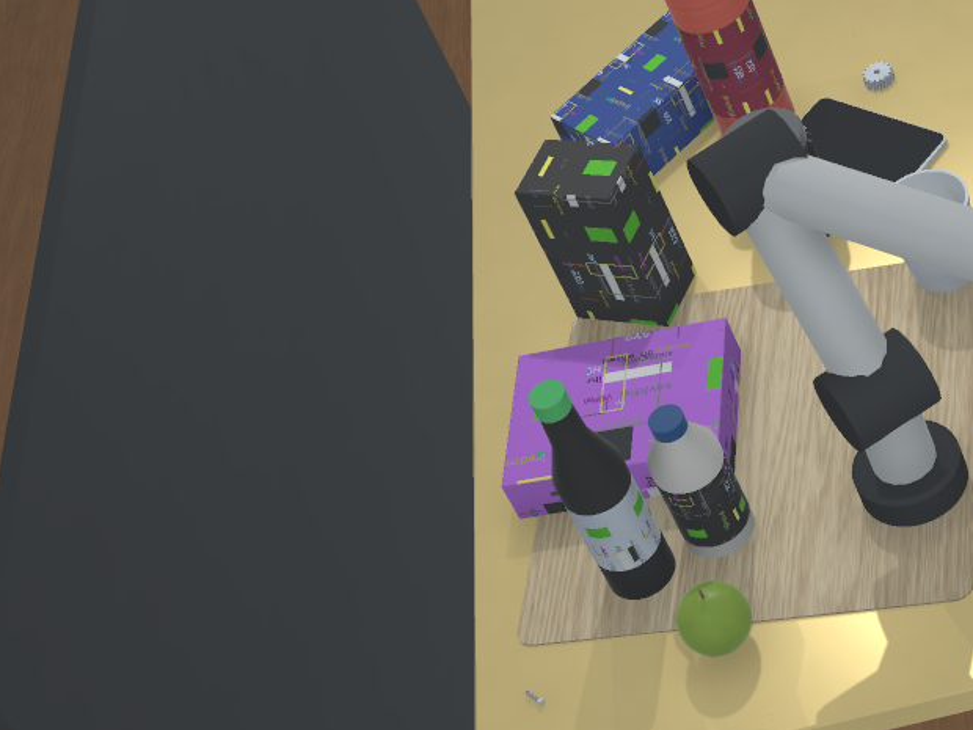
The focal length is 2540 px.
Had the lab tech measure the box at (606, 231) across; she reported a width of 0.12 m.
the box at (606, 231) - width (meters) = 0.12
